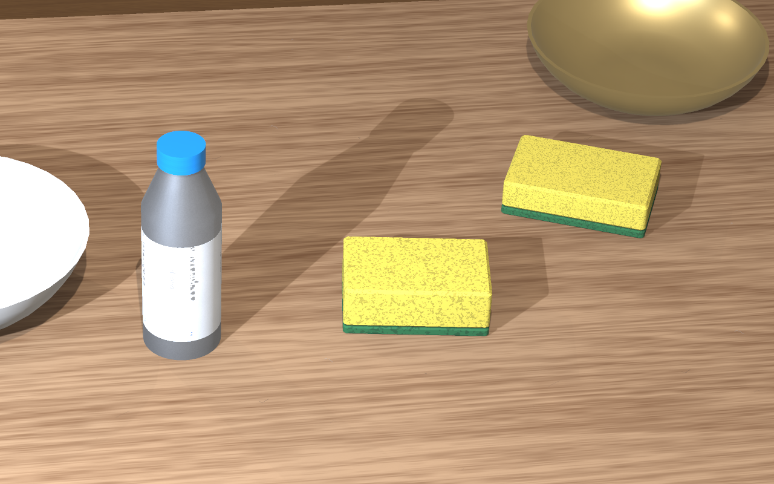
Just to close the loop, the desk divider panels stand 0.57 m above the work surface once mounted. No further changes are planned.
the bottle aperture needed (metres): 0.05
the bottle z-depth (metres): 1.49
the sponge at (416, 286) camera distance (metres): 1.56
